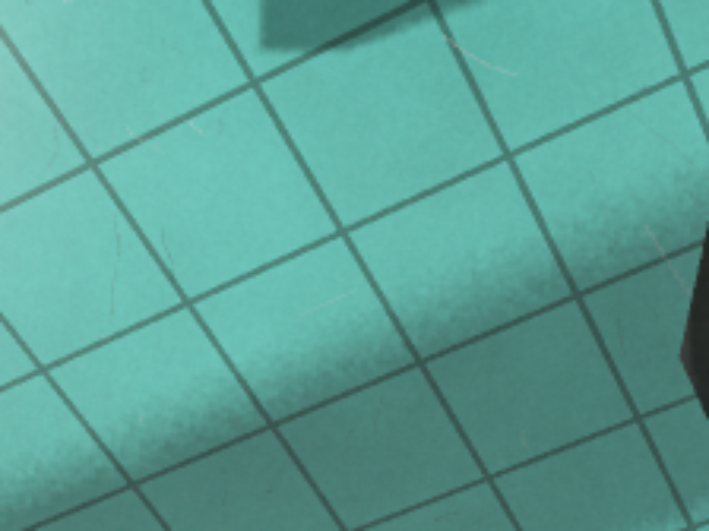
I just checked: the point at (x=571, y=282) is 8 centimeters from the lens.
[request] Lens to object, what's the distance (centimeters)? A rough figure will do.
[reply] 8
